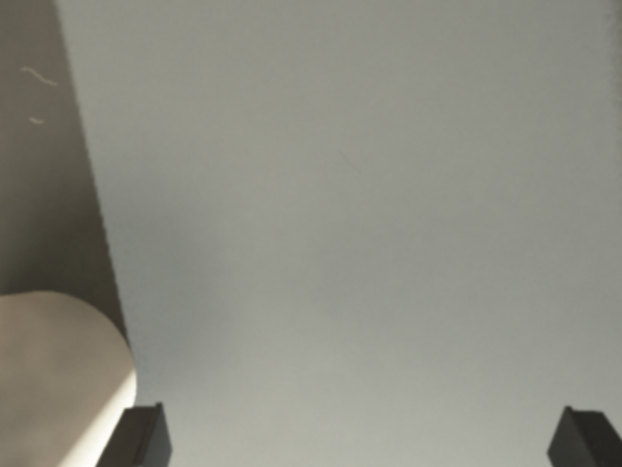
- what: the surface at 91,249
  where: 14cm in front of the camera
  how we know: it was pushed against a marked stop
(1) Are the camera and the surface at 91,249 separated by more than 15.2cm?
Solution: No
